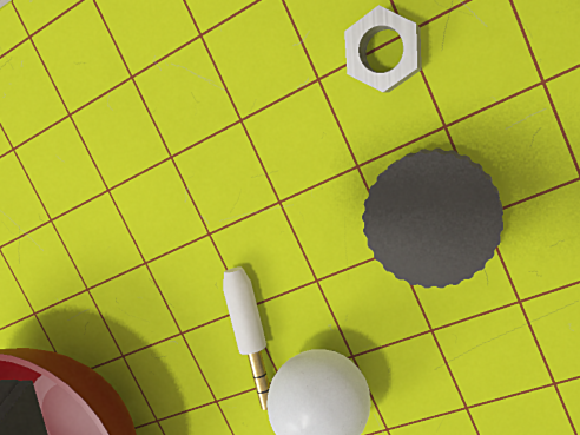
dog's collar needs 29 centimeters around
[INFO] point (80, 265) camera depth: 28 centimeters
